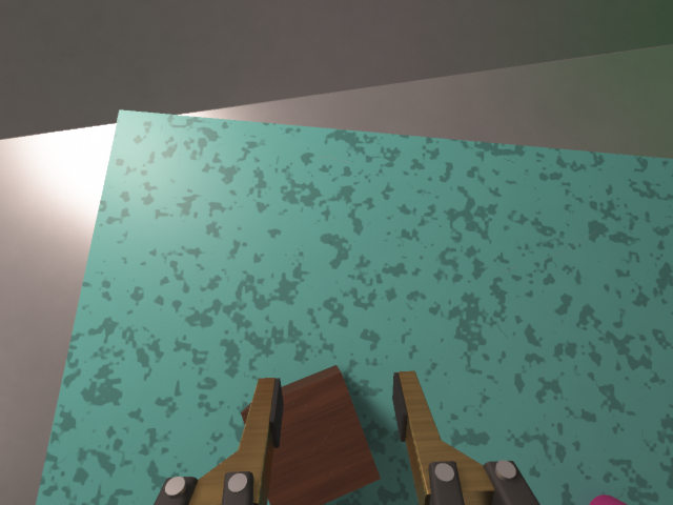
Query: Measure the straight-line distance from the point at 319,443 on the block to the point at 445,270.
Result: 14 centimeters
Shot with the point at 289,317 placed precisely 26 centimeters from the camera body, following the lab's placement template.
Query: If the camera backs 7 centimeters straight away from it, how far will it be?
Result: That comes to 33 centimeters.
